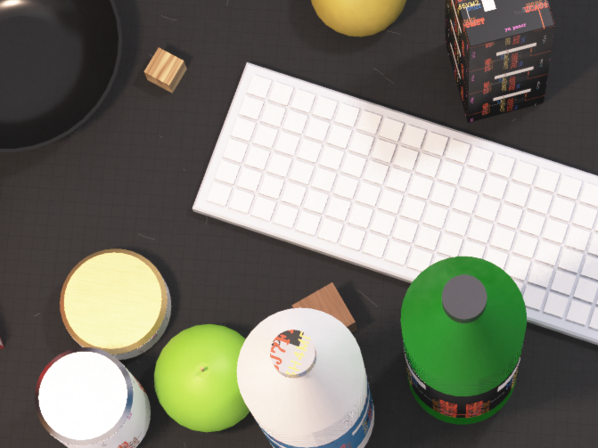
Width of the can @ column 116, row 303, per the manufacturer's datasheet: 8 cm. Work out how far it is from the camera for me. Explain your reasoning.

Real size = 8.0 cm (from the question)
Edge pixels: (64, 284), (169, 320)
Size in pixels = sqrt((169 - 64)^2 + (320 - 284)^2) = 111 px
Focal length: about 2260 px
Distance from the camera = focal length * real size / size in pixels = 2260 * 8.0 / 111 = 162.9 cm
